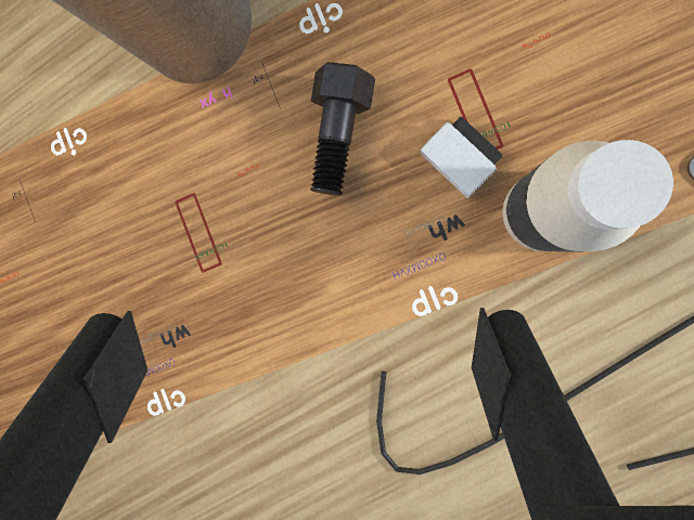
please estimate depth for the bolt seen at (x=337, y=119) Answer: 28 centimetres
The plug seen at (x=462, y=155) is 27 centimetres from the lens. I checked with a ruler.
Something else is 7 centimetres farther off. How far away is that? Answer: 34 centimetres
